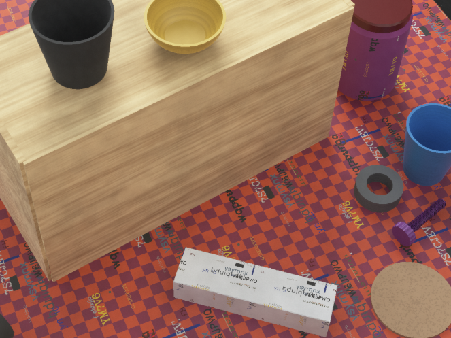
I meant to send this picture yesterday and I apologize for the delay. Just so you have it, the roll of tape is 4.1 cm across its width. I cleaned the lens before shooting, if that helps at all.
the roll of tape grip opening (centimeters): 4.1
